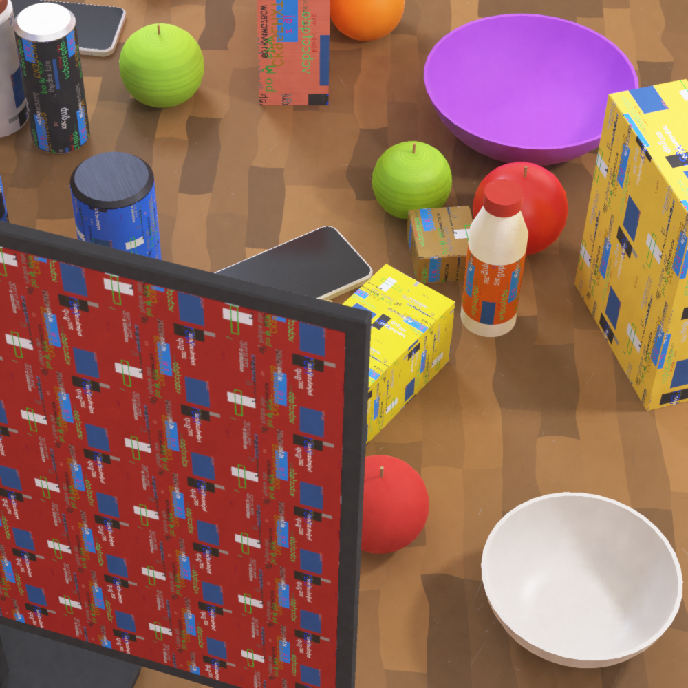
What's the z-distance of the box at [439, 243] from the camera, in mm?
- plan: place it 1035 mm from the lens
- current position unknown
1349
